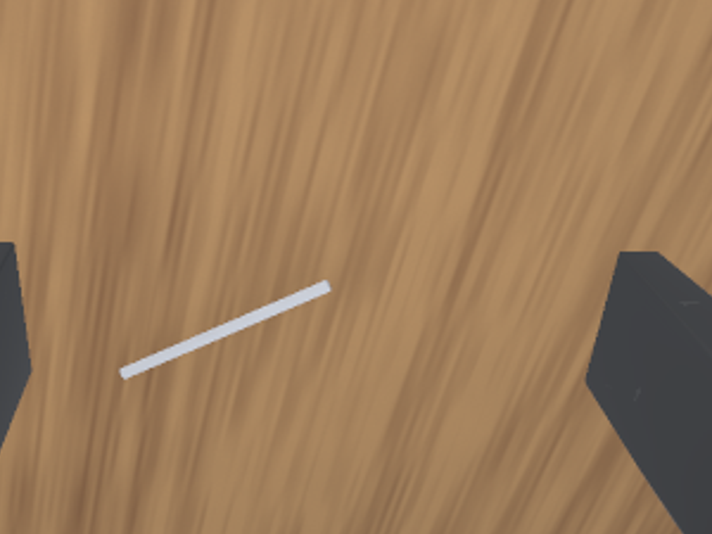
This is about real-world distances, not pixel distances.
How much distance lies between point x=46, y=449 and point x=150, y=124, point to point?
approx 11.3 centimeters
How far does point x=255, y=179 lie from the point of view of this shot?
19.5 centimeters or so.
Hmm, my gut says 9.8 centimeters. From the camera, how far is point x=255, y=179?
The camera is 19.5 centimeters from point x=255, y=179.
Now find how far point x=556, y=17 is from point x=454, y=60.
Approximately 2.5 centimeters.
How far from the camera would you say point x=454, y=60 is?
Around 18.8 centimeters.
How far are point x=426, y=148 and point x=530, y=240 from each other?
I'd say 4.1 centimeters.
